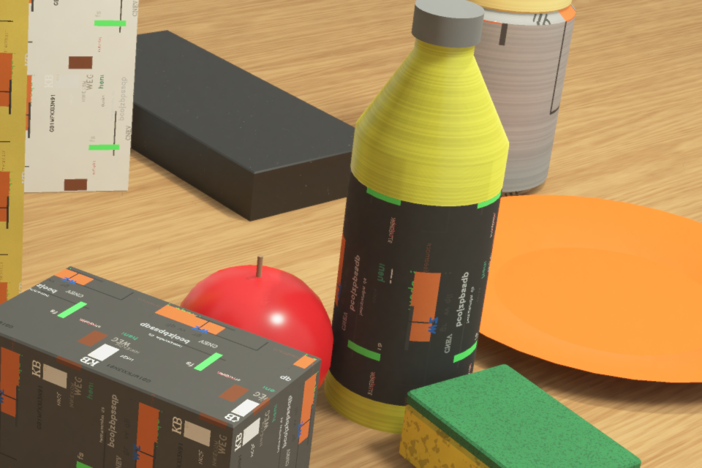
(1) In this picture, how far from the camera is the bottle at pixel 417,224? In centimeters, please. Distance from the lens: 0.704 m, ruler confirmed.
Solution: 70.4 cm
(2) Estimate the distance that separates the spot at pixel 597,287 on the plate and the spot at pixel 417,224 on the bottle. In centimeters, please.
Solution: 22.8 cm
